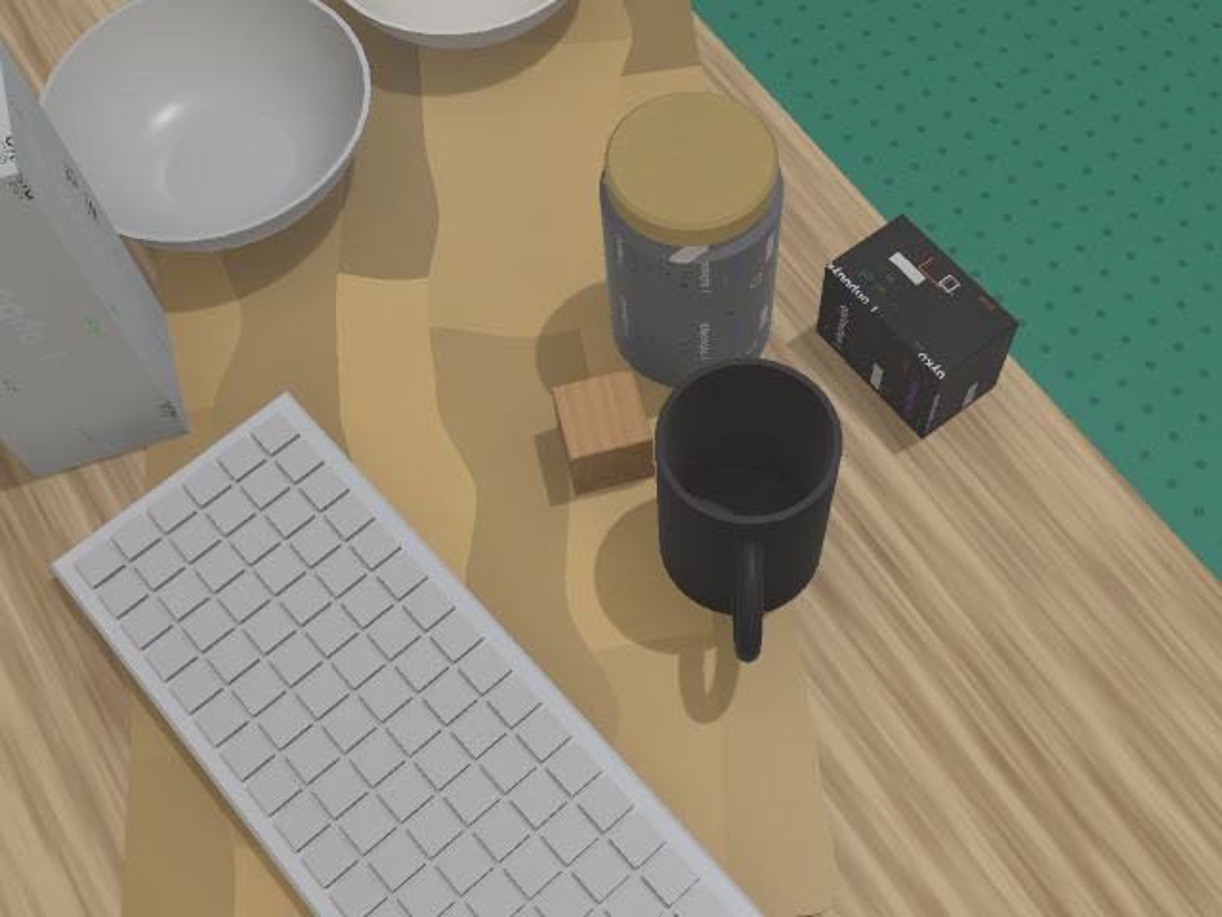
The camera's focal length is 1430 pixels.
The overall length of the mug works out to 119 millimetres.
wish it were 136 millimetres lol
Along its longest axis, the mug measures 119 millimetres.
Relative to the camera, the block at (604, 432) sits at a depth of 621 millimetres.
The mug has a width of 68 millimetres.
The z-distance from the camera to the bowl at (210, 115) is 756 millimetres.
